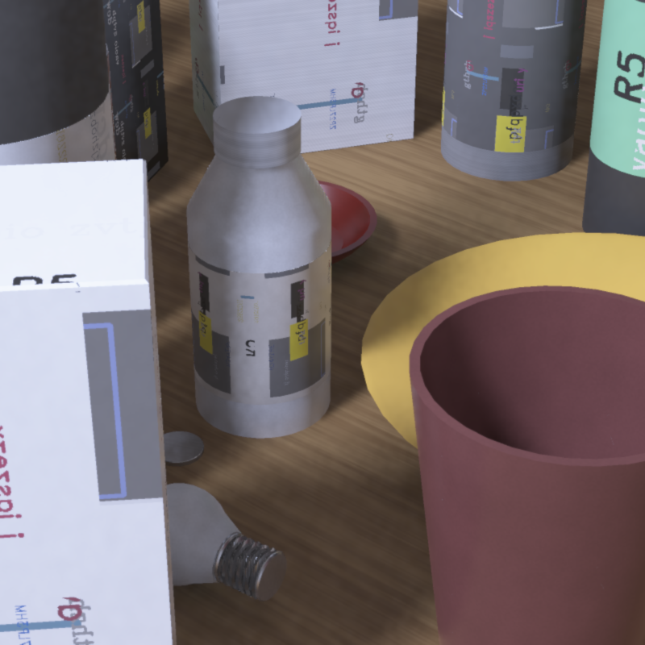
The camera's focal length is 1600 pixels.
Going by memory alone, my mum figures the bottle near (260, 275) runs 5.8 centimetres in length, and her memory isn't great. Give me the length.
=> Along its longest axis, the bottle near (260, 275) measures 12.4 centimetres.
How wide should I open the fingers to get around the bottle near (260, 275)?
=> The physical width of the bottle near (260, 275) comes out to 5 centimetres.
